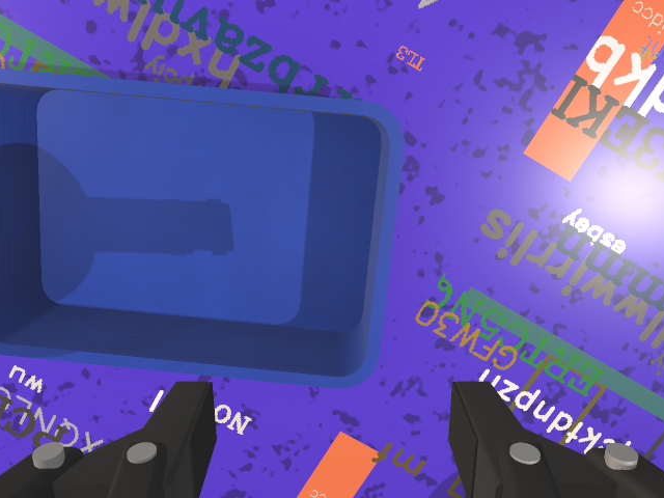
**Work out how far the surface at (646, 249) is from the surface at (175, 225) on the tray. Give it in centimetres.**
20

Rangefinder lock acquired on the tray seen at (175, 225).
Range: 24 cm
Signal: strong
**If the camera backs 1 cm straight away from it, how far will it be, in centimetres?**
25

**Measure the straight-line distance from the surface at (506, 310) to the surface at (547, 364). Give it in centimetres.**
3.2

